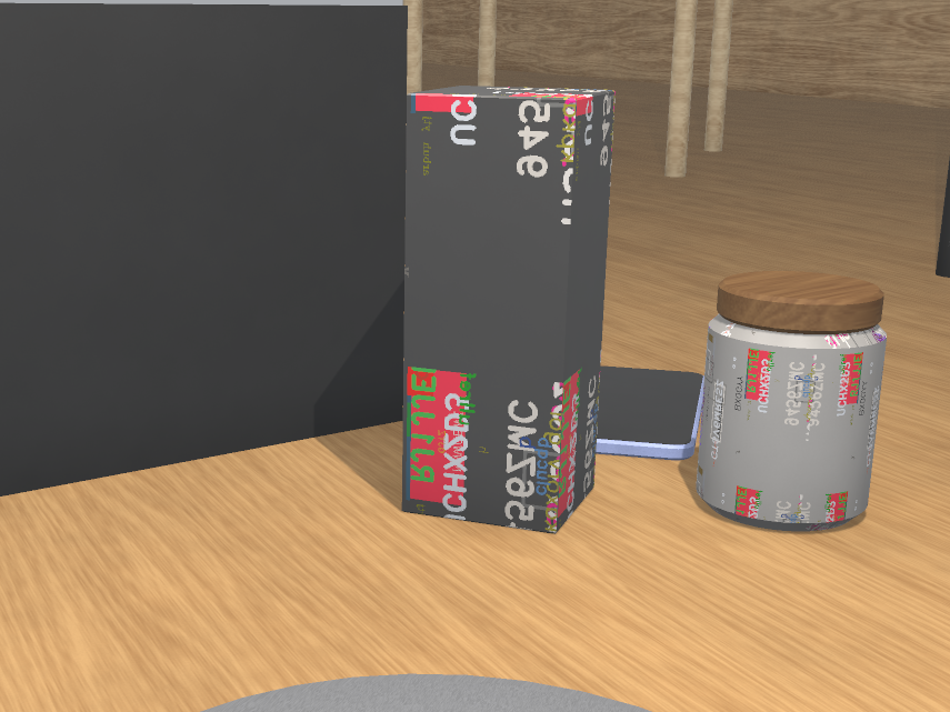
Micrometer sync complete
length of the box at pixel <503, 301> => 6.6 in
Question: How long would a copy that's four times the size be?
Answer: That comes to 26.4 in.

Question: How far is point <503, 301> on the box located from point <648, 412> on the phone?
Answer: I get 7.2 in.

